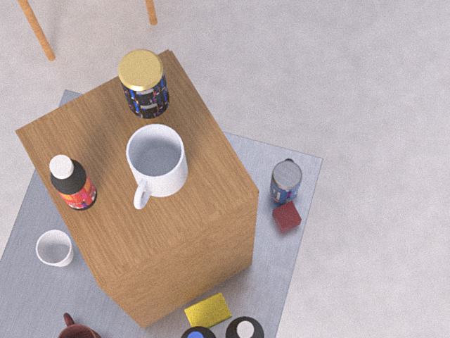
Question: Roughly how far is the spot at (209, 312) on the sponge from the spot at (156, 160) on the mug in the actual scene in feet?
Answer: around 1.9 feet

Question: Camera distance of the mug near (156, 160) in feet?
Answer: around 4 feet

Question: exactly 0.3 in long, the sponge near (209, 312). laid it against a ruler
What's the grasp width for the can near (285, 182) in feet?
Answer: around 0.2 feet

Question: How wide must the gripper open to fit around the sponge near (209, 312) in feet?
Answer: around 0.2 feet

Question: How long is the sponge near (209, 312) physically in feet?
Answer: Roughly 0.3 feet. The 0.3 in figure must have the wrong number or unit.

